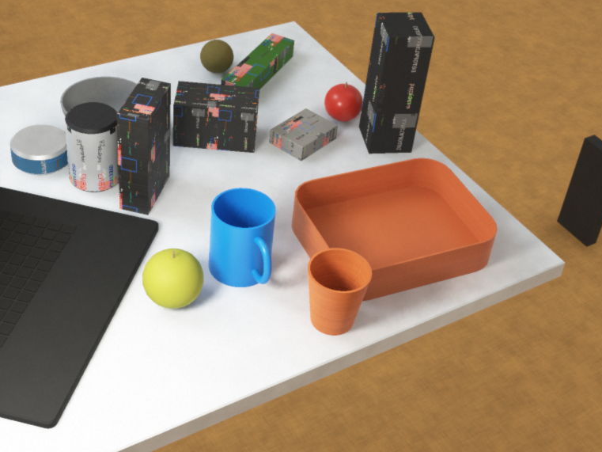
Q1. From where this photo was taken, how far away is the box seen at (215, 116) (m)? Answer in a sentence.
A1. I'd estimate 1.47 metres.

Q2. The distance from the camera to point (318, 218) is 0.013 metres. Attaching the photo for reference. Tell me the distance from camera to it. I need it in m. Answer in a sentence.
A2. Roughly 1.41 metres. The 0.013 metres figure must have the wrong number or unit.

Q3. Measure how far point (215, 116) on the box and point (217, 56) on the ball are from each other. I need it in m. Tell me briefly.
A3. About 0.2 metres.

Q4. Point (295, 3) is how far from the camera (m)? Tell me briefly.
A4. Close to 3.75 metres.

